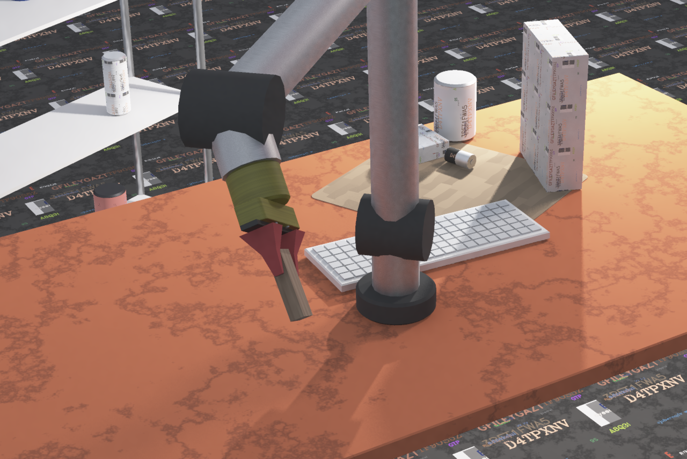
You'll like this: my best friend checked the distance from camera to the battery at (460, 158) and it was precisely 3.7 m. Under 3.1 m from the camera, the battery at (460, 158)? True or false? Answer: false
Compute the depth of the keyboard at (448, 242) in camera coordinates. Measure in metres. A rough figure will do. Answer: 3.3 m
